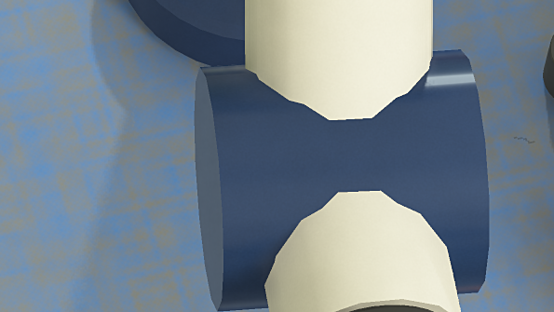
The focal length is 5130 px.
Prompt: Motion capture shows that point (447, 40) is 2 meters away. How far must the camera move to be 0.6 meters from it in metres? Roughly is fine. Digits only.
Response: 1.4

